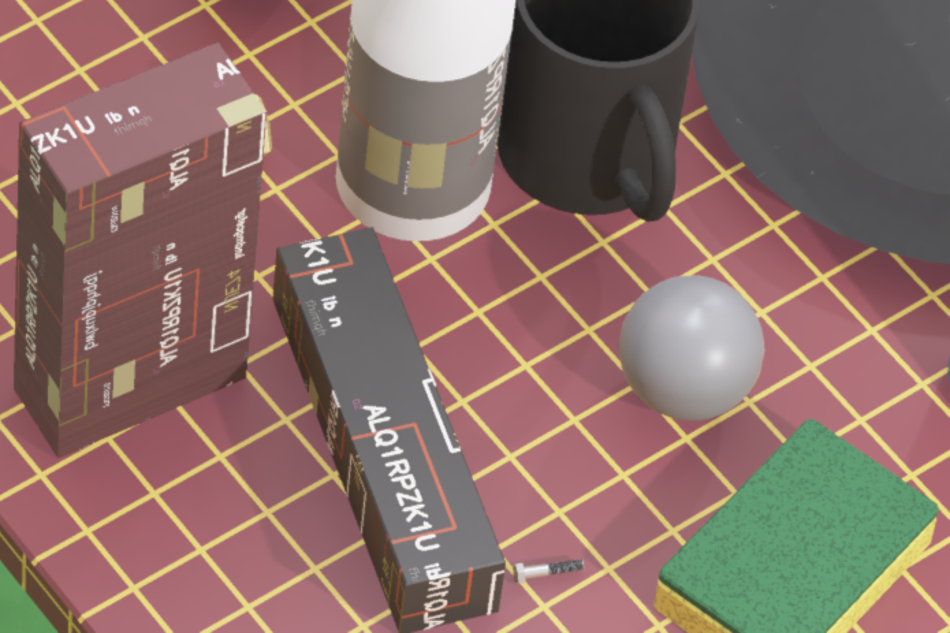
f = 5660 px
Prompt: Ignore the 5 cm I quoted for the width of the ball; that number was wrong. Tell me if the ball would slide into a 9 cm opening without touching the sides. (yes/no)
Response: yes

